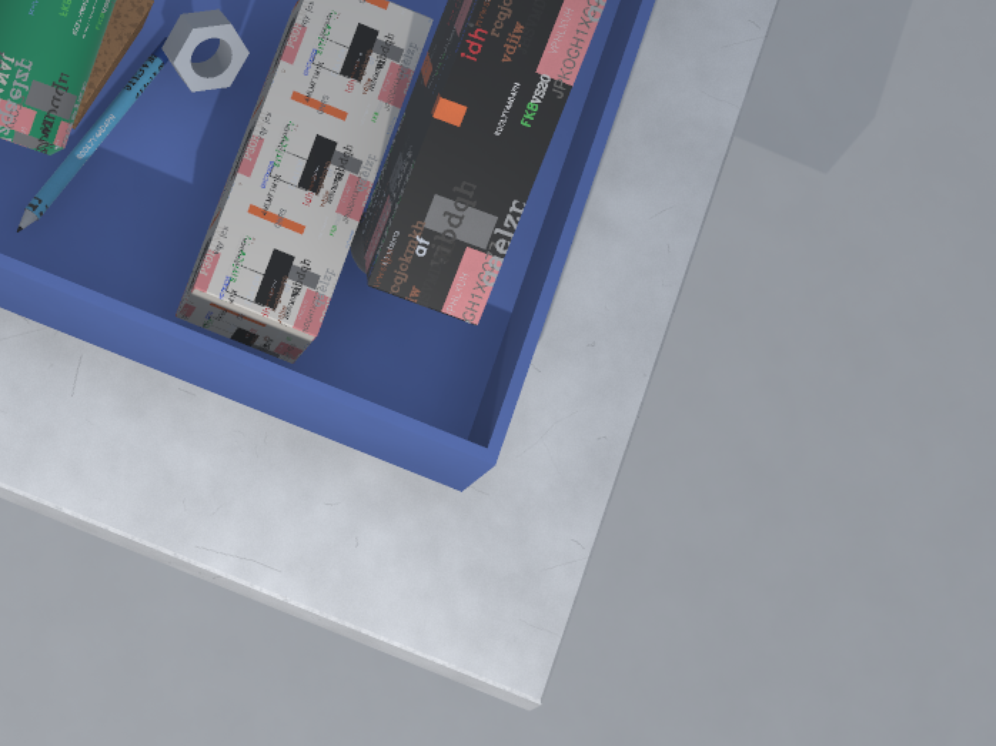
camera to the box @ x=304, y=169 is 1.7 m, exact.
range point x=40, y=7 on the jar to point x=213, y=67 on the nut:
0.15 m
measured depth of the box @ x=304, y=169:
1.7 m
